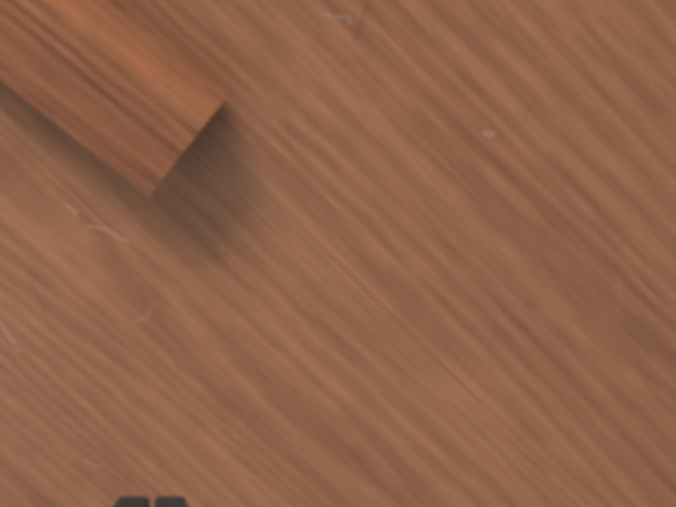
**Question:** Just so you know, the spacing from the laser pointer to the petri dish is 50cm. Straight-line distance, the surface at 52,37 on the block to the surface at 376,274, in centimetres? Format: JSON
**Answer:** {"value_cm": 10}

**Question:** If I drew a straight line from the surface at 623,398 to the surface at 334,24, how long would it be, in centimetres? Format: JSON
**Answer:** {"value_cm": 12}

